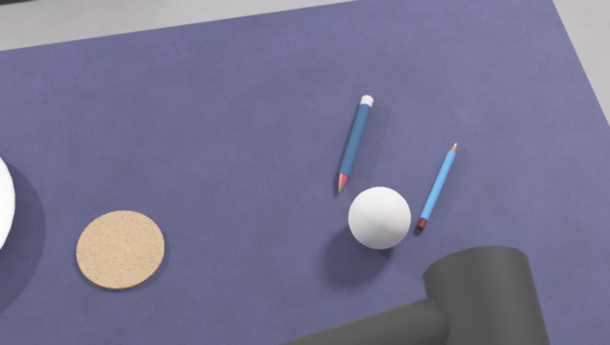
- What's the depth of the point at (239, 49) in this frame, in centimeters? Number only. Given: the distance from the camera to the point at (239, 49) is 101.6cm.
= 101.6
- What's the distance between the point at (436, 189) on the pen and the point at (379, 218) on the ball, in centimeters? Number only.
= 9.5
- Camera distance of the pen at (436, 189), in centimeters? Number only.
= 92.4
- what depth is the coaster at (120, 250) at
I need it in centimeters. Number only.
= 88.5
